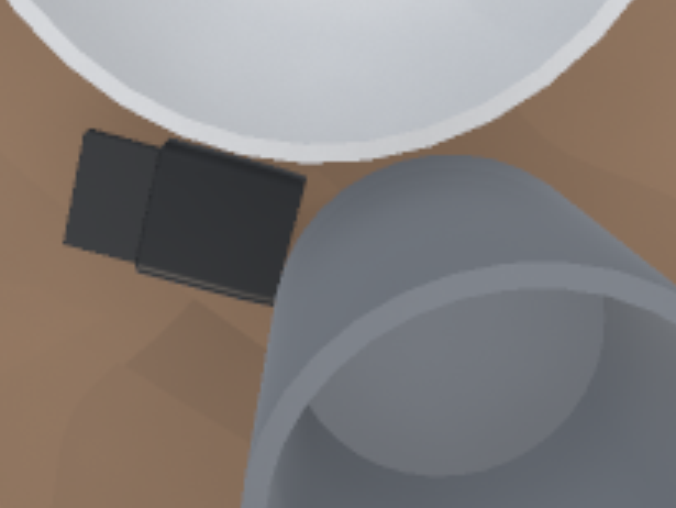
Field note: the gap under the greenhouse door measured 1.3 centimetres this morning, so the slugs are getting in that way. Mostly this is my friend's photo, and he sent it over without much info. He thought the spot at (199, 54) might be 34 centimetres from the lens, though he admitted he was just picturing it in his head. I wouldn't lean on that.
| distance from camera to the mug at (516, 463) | 21 centimetres |
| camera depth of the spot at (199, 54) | 18 centimetres |
